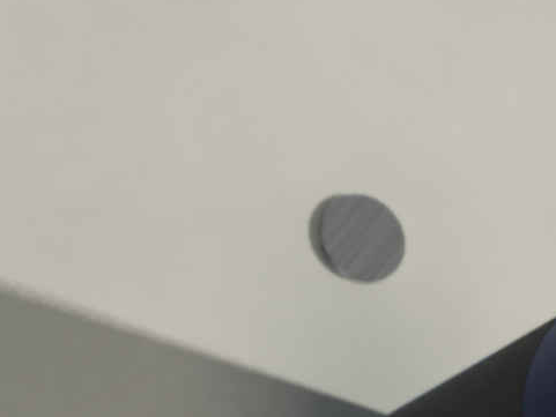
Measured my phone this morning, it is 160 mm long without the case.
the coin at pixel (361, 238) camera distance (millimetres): 259
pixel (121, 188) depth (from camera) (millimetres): 246
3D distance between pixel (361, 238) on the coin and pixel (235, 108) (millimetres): 36
